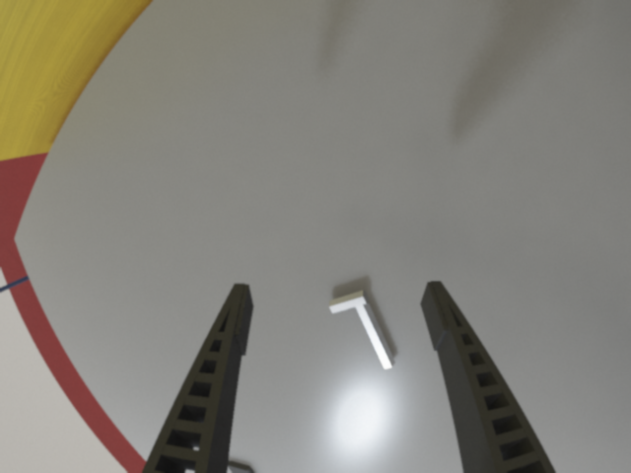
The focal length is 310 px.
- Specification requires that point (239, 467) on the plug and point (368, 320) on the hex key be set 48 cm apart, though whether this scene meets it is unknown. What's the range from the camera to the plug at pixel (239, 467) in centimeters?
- 32.1 cm
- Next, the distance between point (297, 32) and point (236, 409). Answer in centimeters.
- 33.9 cm
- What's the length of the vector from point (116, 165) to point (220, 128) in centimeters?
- 13 cm
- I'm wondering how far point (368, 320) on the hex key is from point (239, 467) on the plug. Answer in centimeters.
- 30.5 cm
